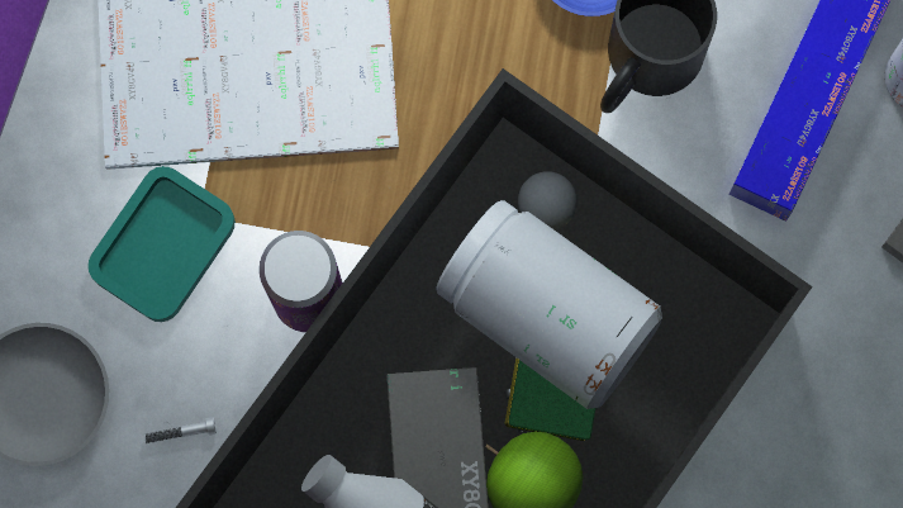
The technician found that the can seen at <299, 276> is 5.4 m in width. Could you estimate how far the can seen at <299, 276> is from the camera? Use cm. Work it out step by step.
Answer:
5.4 m can't be right, so I'll go by the picture.
True span: about 5.5 cm
Edges: (264, 252), (329, 300)
Apparent span = sqrt((329 - 264)^2 + (300 - 252)^2) = 81 px
Focal length: about 2660 px
Distance from the camera = focal length * true span / apparent span = 2660 * 5.5 / 81 = 180.6 cm
